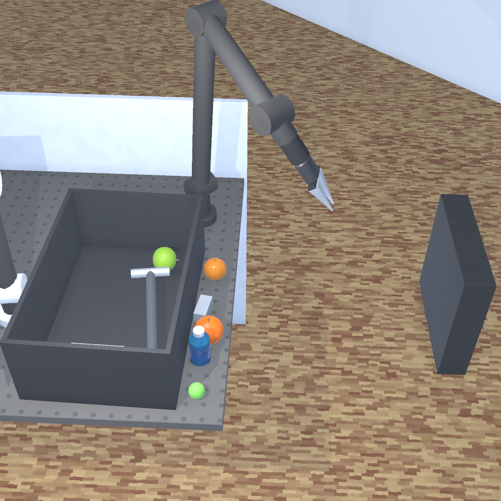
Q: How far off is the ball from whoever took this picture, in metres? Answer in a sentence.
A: It's 1.72m away.
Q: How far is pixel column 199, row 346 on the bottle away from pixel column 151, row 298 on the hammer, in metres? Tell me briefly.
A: Around 0.22m.
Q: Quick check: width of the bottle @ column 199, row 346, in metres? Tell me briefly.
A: Somewhere near 0.05m.
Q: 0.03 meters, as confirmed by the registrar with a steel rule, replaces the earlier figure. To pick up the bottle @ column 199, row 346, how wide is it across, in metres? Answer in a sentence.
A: The stated value is 0.03m.
